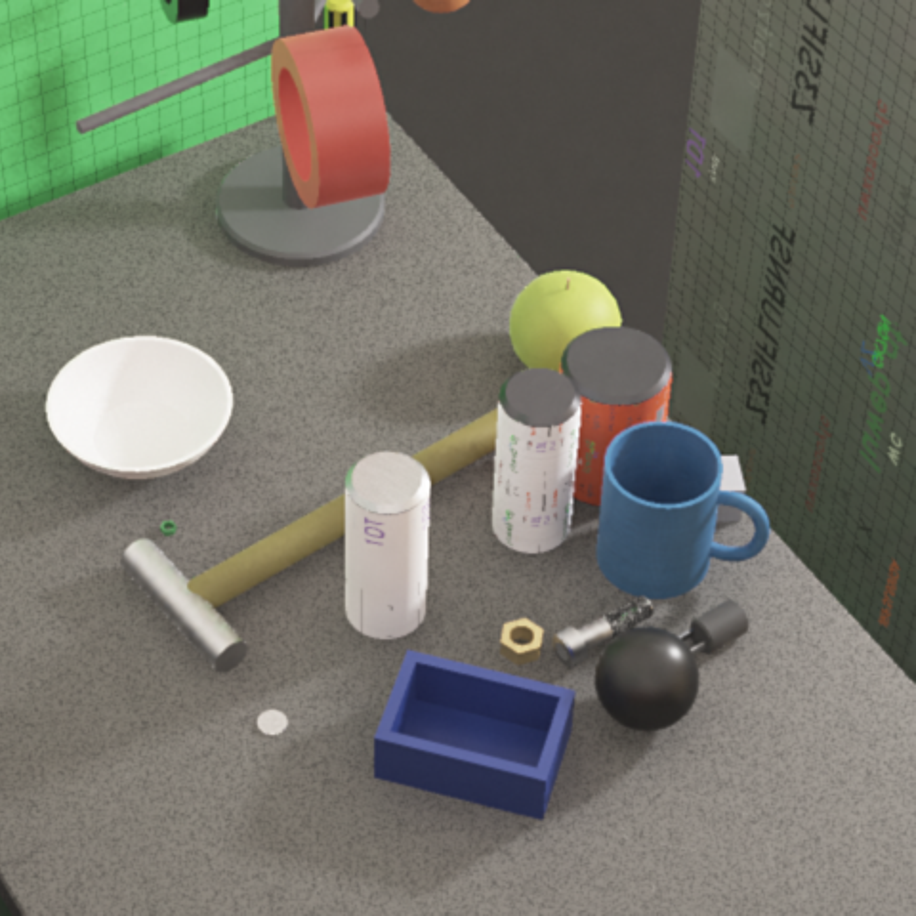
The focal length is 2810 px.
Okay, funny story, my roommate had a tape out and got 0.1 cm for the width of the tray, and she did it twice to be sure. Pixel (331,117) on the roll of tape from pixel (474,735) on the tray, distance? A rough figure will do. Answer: 0.4 meters
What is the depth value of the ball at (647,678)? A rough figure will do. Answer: 1.8 meters
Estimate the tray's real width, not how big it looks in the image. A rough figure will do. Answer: 0.1 cm can't be right. It looks like about 0.1 meters.
